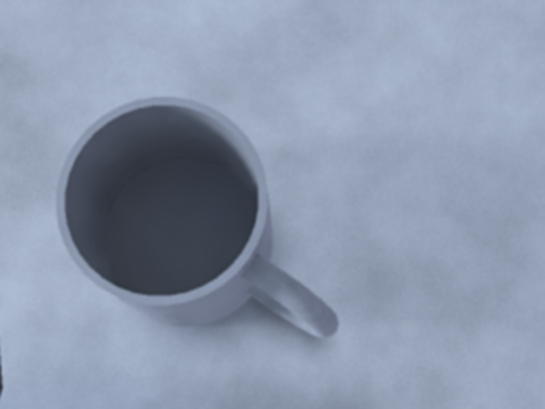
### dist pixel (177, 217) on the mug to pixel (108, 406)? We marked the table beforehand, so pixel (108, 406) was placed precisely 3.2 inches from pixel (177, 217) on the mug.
3.2 inches

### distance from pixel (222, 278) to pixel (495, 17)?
Approximately 7.2 inches

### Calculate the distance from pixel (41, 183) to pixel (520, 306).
Approximately 8 inches

